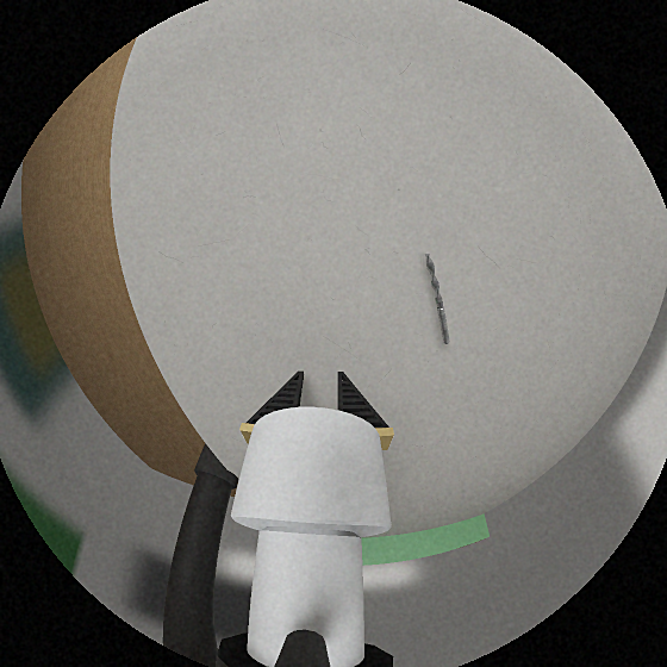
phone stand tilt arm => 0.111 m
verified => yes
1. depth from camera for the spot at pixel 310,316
Looks like 0.154 m.
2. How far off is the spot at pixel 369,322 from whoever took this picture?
0.156 m.
